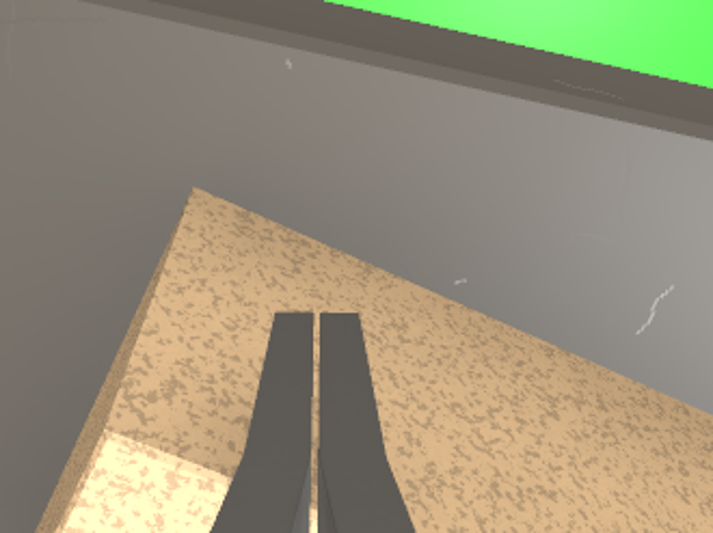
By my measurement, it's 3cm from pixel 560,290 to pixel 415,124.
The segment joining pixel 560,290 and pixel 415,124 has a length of 3cm.
